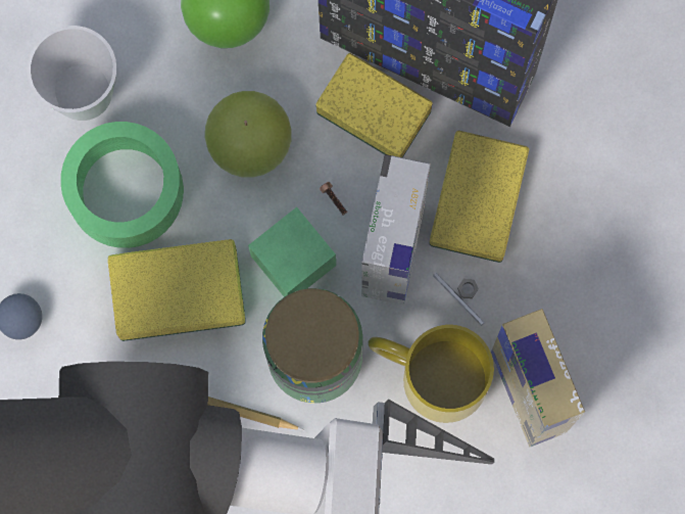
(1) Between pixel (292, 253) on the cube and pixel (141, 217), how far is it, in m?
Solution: 0.14 metres
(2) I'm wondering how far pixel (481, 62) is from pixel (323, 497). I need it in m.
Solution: 0.44 metres
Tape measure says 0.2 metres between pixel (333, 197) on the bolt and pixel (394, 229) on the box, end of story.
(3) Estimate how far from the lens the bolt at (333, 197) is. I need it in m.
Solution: 2.17 metres
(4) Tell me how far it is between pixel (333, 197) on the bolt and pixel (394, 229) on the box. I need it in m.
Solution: 0.2 metres
